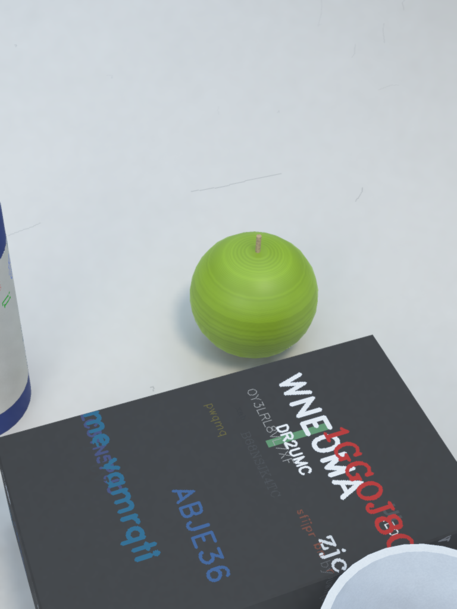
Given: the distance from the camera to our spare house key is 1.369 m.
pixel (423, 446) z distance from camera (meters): 0.392
